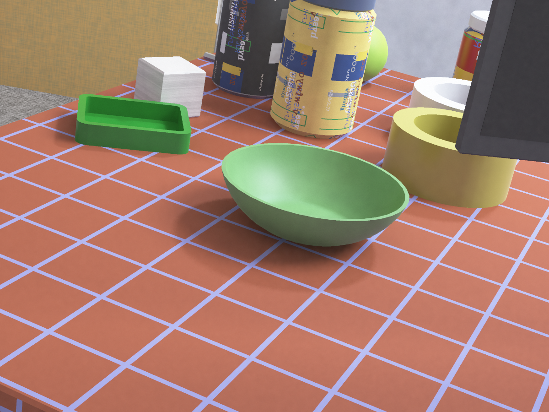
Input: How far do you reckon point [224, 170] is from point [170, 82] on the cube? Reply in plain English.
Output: Just about 205 mm.
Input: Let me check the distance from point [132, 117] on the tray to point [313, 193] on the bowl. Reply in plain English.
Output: 201 mm or so.
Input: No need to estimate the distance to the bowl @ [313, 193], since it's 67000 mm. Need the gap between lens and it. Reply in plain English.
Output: That 67000 mm doesn't fit this picture. I'd estimate 754 mm.
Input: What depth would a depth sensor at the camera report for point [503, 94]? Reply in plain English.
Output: 516 mm or so.
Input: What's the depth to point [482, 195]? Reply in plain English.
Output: Approximately 805 mm.
